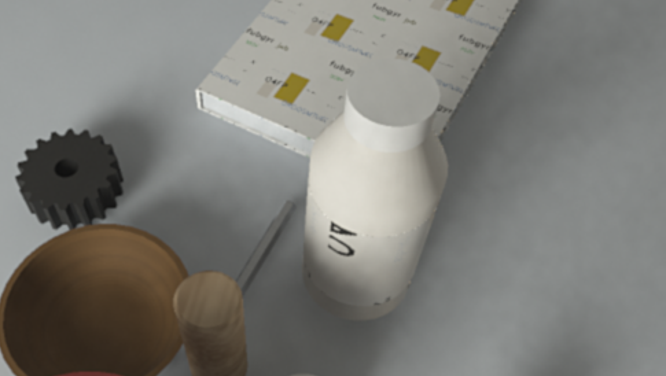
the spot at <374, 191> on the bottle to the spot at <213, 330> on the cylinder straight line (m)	0.07
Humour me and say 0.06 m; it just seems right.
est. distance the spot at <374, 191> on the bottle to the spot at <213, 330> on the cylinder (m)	0.07
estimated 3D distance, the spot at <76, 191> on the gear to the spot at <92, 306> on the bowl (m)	0.06
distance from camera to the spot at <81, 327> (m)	0.31
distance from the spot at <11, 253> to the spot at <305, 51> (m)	0.19
